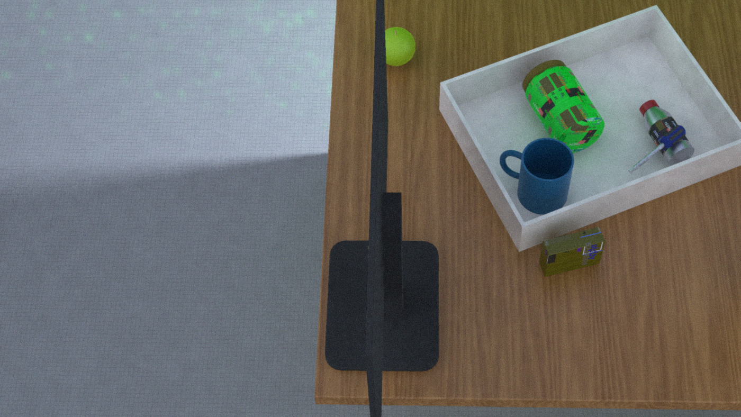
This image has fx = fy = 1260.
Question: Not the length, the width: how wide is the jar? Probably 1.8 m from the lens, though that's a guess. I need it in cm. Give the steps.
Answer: Distance: about 203.3 cm
Edges: (540, 120), (585, 91)
Size in pixels = sqrt((585 - 540)^2 + (120 - 91)^2) = 54 px
Physical size = distance * size in pixels / focal length = 203.3 * 54 / 1260 = 8.7 cm
